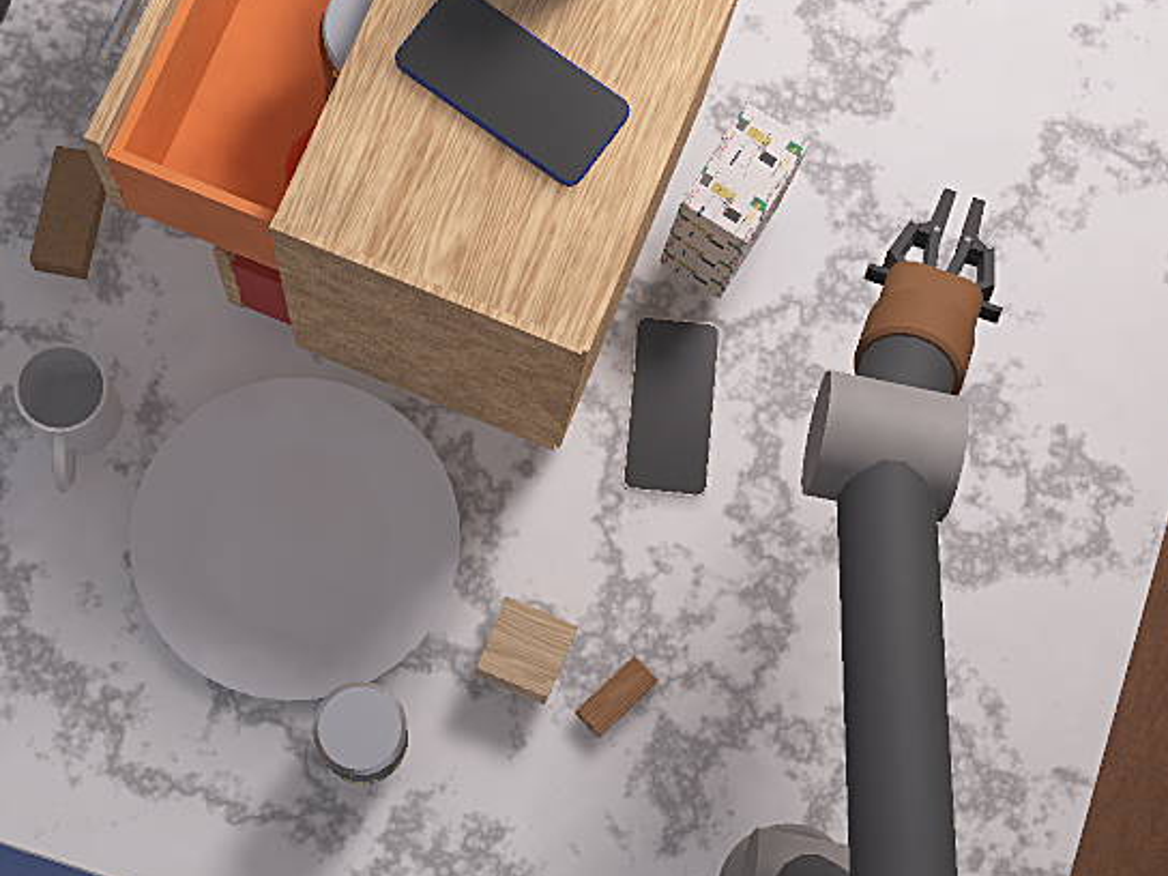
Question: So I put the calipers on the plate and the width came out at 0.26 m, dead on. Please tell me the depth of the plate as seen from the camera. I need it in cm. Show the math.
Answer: Actual span ≈ 26.0 cm, as given
Endpoints: (129, 538), (458, 538)
Apparent span = 458 - 129 = 329 px
Focal length ≈ 2330 px
Depth = focal length * actual span / apparent span = 2330 * 26.0 / 329 = 184.1 cm
